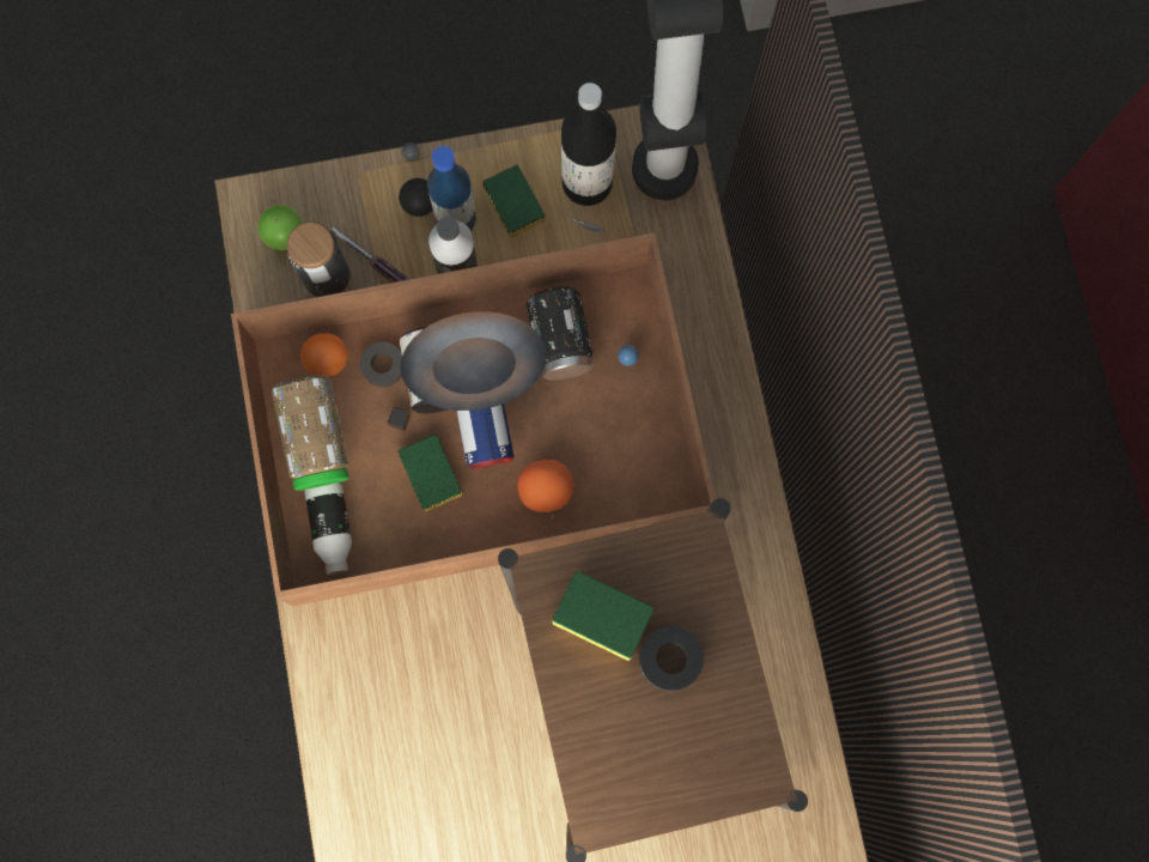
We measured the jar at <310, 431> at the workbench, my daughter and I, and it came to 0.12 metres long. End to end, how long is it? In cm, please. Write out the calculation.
True span = 12.0 cm, as given
So the length is 12.0 cm.
